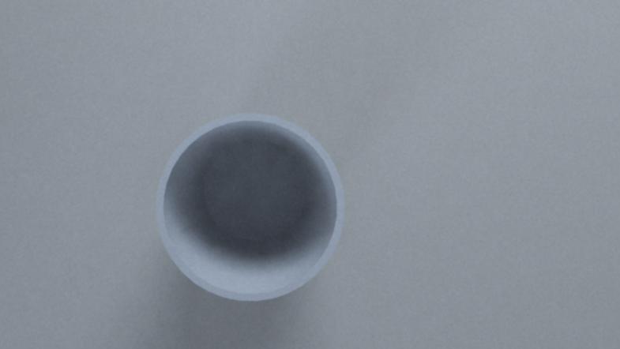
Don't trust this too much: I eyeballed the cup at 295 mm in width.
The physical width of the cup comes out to 74 mm.
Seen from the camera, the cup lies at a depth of 647 mm.
